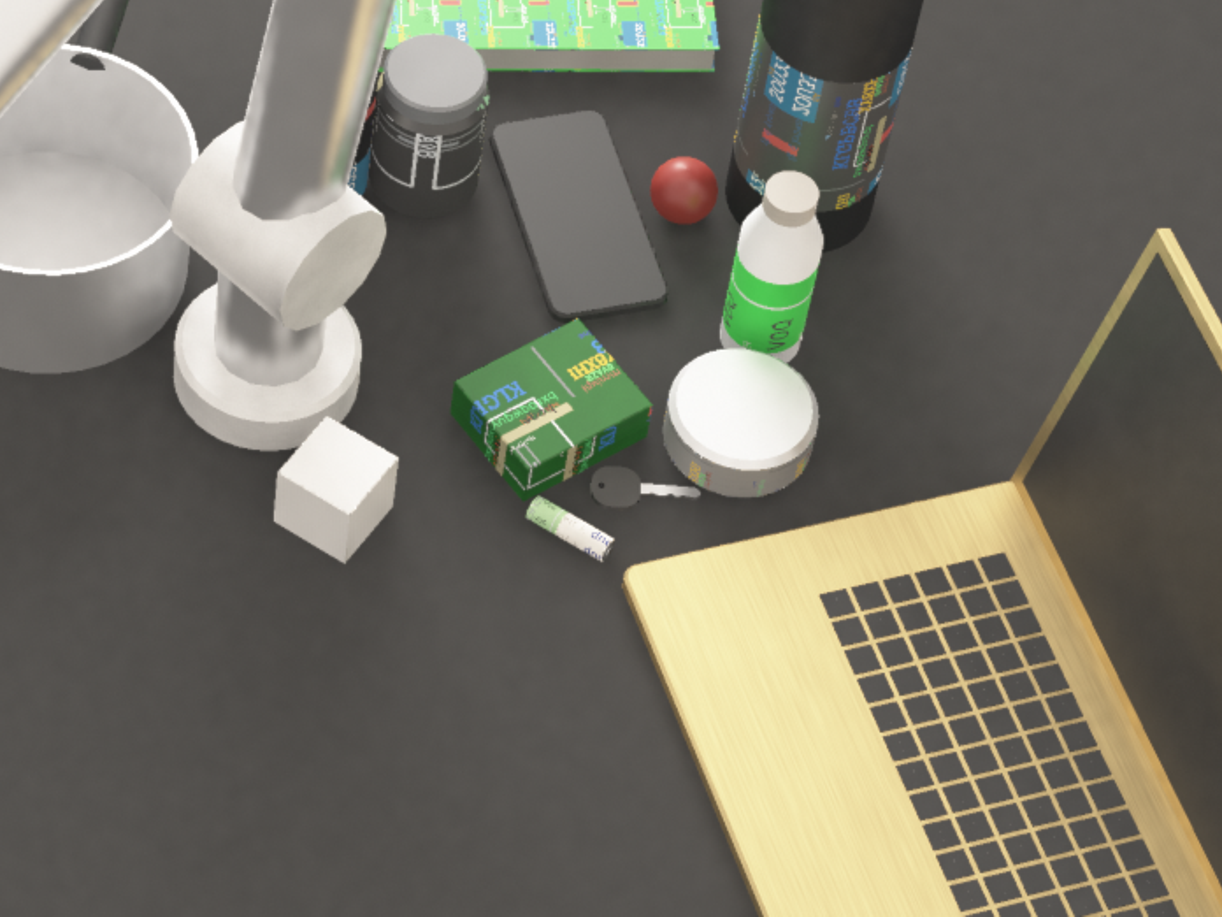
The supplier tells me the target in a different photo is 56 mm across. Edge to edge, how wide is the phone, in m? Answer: about 0.07 metres
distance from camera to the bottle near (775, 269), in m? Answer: about 2.46 metres
